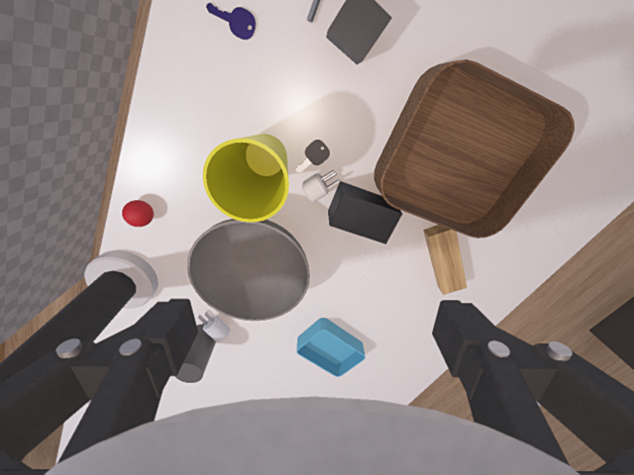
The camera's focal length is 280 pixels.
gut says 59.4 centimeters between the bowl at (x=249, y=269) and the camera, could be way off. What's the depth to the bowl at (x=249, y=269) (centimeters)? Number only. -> 40.2
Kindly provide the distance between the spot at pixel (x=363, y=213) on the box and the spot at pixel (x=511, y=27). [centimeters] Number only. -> 23
